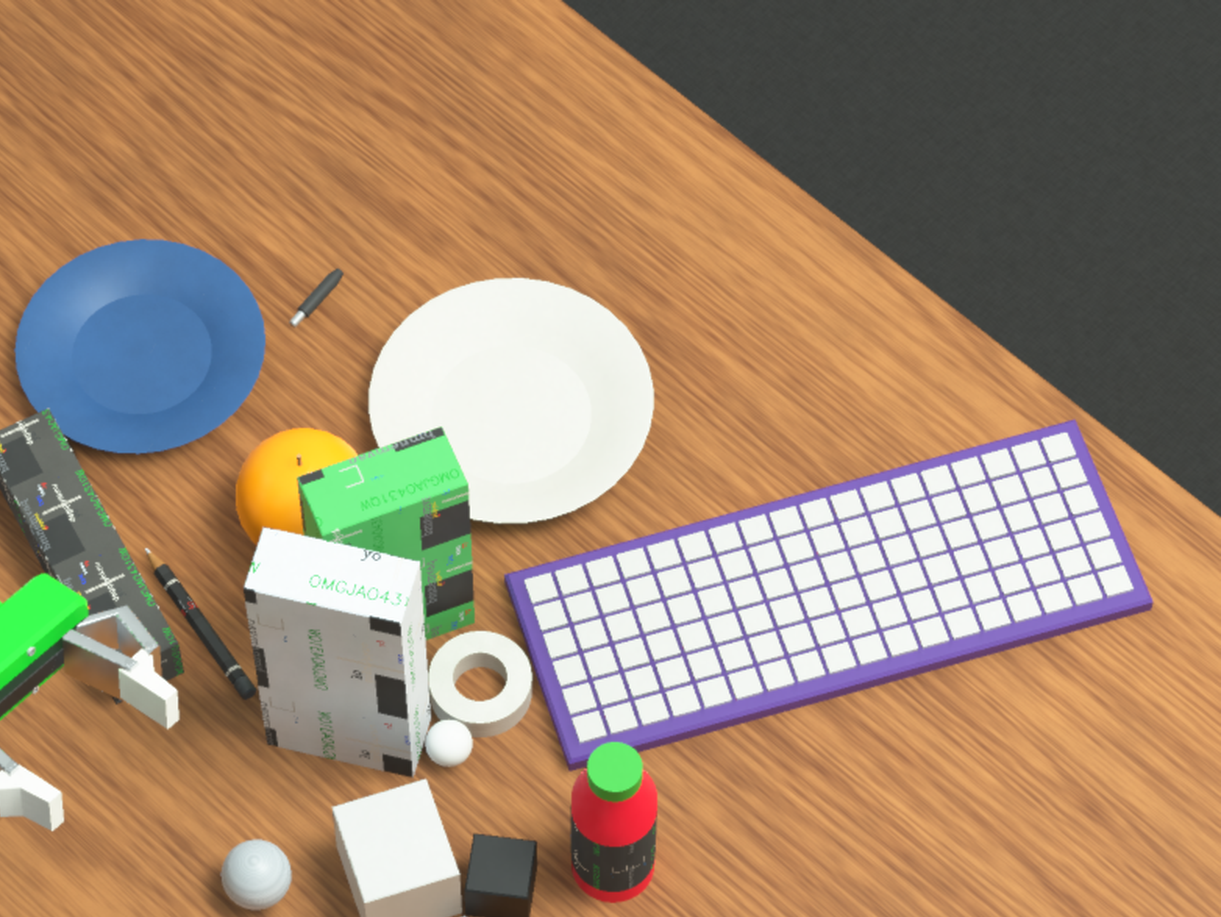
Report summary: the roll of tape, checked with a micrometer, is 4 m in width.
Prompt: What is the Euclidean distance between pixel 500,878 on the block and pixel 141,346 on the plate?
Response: 0.43 m

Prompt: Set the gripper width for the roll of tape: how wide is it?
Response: It looks closer to 0.06 m, so I'd double-check that 4 m.

